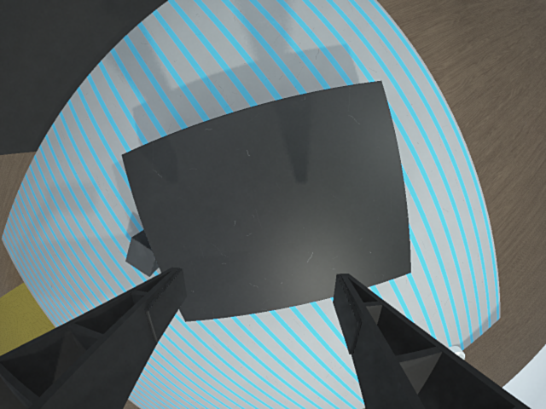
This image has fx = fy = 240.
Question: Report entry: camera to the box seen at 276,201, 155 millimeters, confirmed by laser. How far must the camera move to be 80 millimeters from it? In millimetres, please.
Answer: 75 millimeters

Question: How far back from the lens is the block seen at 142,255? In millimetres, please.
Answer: About 201 millimeters

